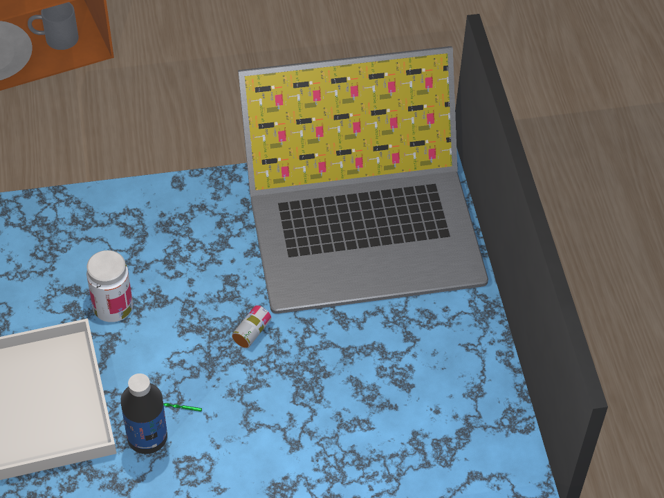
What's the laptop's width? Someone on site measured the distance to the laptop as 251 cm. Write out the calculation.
Depth ≈ 251.0 cm (as stated)
Endpoints: (249, 193), (456, 165)
Span in pixels = √((456 - 249)² + (193 - 165)²) = 209 px
Focal length ≈ 1520 px
Physical span = depth × span in pixels / focal length = 251.0 × 209 / 1520 = 34.5 cm
